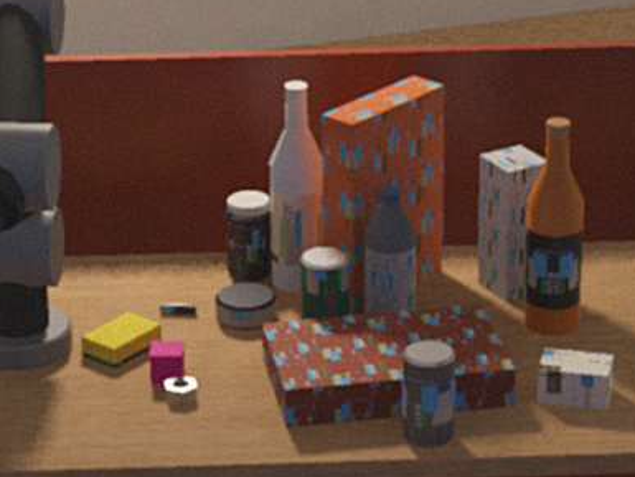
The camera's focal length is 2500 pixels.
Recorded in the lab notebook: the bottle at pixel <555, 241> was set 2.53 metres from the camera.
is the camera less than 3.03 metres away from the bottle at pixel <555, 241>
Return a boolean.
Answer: True
